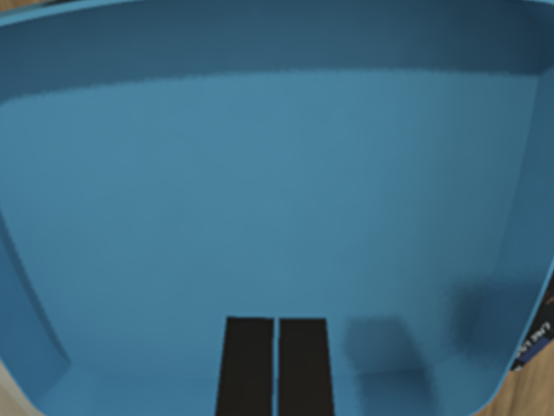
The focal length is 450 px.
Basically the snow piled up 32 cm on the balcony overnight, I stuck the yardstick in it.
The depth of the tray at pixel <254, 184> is 17.5 cm.
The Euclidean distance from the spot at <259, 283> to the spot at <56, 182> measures 10 cm.
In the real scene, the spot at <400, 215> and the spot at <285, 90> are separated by 7.1 cm, point to point.
